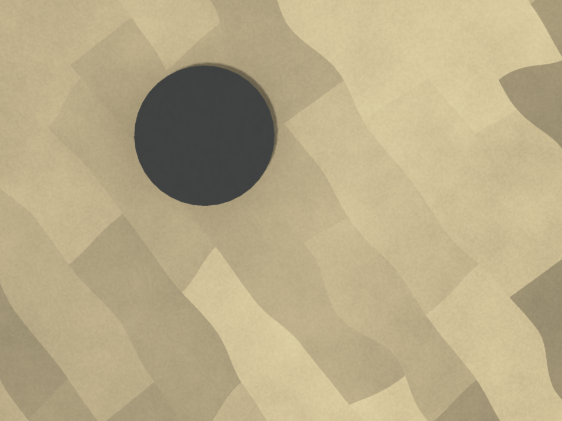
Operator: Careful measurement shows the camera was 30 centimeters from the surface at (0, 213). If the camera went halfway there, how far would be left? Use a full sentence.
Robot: That comes to 15 centimeters.
